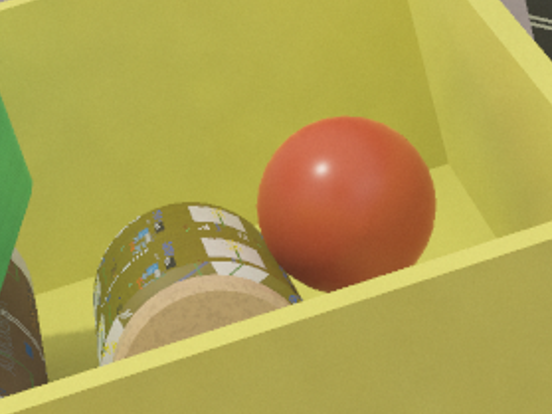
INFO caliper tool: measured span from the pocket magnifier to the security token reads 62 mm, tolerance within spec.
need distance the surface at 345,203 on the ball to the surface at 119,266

81 mm

